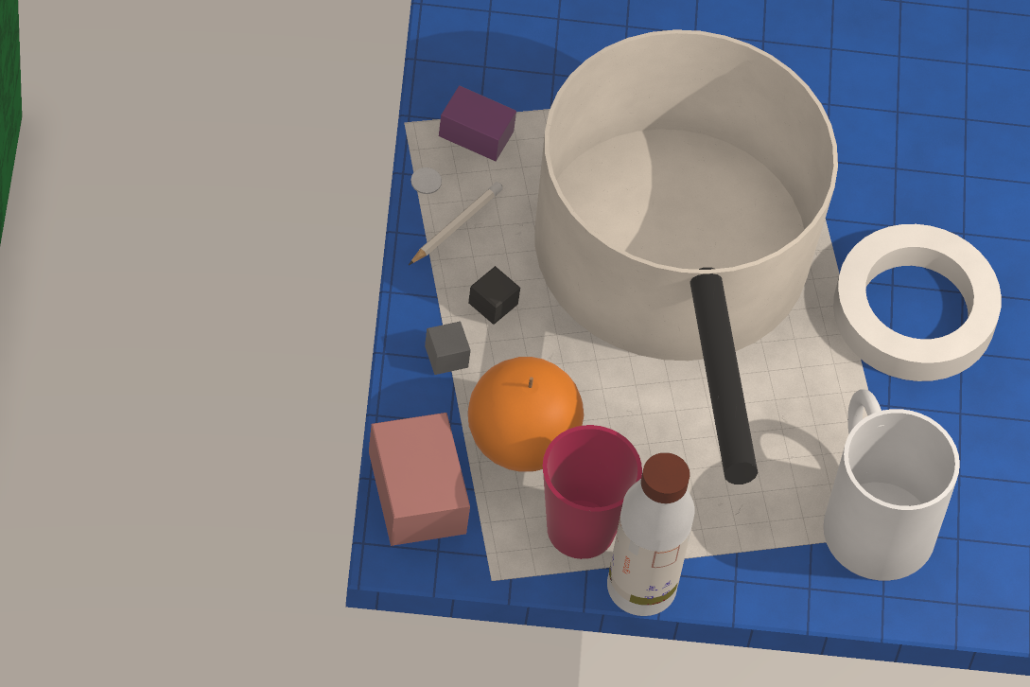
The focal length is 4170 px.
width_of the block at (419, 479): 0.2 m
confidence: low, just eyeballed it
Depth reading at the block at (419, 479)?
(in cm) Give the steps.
Actual size ≈ 5.6 cm
Edge pixels: (378, 488), (460, 469)
Size in the image = √((460 − 378)² + (488 − 469)²) = 84 px
Distance from the camera = focal length × actual size / size in the image = 4170 × 5.6 / 84 = 278.0 cm
